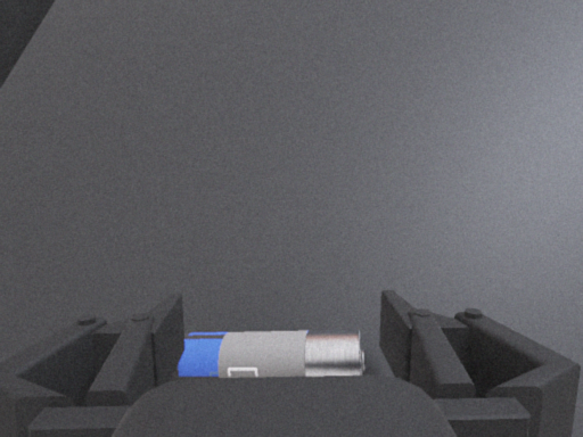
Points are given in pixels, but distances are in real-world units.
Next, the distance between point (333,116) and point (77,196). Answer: ~15.4 cm.
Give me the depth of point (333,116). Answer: ~21.7 cm.
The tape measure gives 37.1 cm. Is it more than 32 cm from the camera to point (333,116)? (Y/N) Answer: Y.
